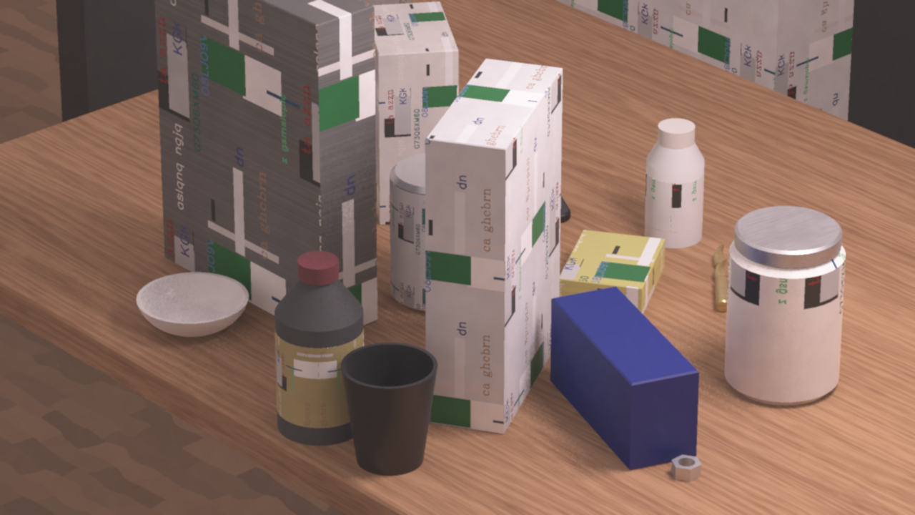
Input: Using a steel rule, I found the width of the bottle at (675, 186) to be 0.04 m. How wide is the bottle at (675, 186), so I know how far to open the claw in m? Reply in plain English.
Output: 0.04 m
